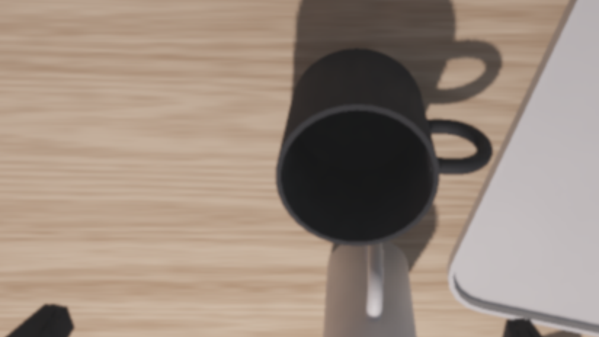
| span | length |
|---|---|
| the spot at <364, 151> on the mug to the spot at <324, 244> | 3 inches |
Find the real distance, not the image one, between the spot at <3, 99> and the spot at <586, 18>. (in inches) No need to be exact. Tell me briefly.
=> I get 13 inches.
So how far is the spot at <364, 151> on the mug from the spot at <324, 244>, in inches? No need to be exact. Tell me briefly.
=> The answer is 3 inches.
